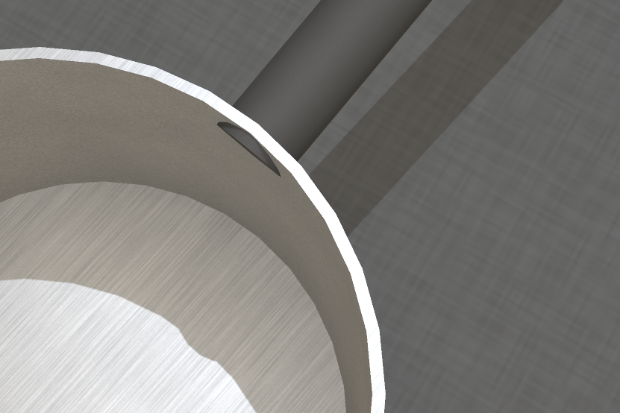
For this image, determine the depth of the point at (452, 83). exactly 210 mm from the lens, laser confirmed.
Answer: 210 mm
